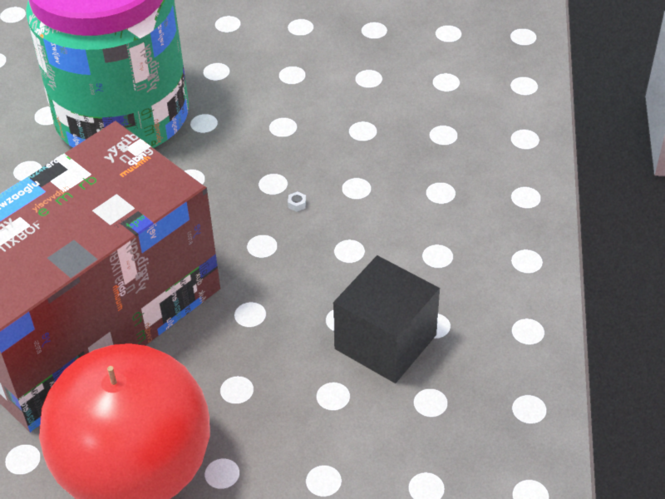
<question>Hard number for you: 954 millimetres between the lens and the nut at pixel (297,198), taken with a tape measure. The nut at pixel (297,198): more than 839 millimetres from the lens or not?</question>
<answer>Yep</answer>
